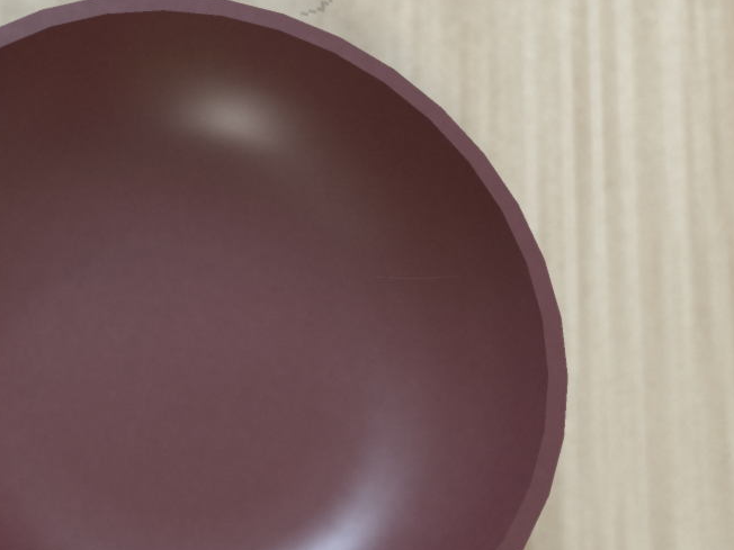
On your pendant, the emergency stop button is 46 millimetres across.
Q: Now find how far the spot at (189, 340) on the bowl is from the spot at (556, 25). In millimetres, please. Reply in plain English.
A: The segment joining the spot at (189, 340) on the bowl and the spot at (556, 25) has a length of 91 millimetres.
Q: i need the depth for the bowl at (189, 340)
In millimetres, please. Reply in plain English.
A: Seen from the camera, the bowl at (189, 340) lies at a depth of 339 millimetres.
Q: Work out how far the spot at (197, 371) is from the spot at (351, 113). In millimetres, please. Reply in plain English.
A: Between the spot at (197, 371) and the spot at (351, 113), the distance is 46 millimetres.
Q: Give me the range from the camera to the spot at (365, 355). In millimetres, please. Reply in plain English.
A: Measured from the camera, the spot at (365, 355) is 346 millimetres away.
